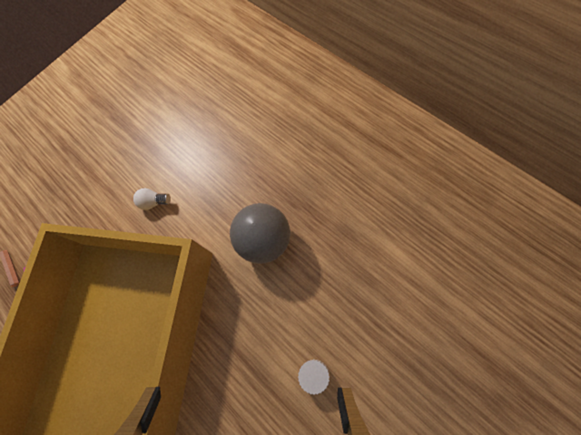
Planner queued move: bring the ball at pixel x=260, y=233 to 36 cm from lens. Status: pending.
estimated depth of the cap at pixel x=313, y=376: 30 cm
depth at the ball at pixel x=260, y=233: 30 cm
